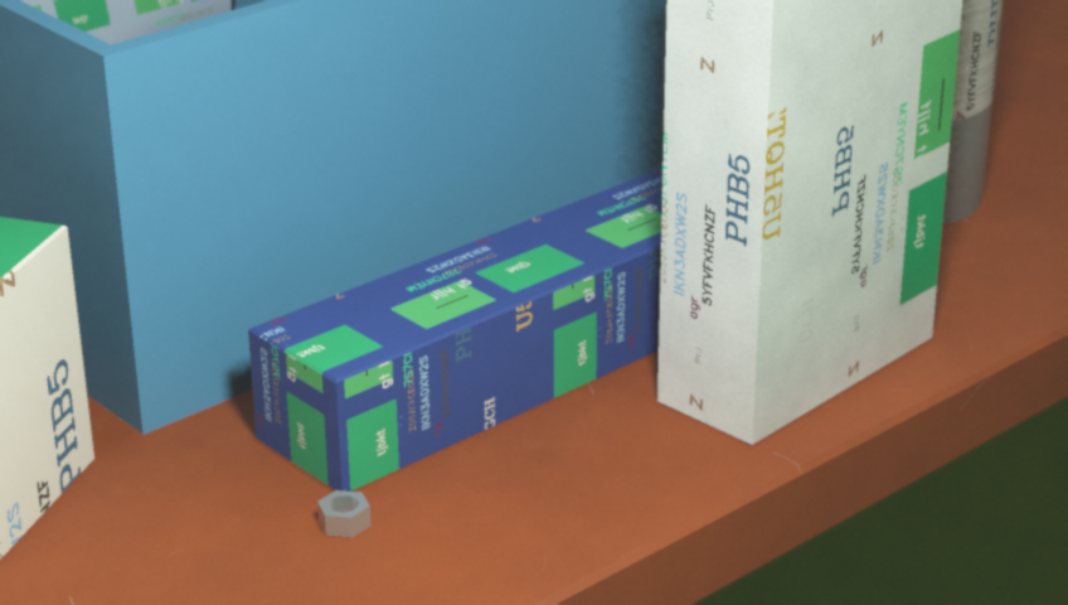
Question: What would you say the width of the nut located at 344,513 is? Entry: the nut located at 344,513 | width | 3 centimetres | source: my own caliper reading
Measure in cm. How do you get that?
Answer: True size: about 3.0 cm (your figure)
Answer: 3.0 cm
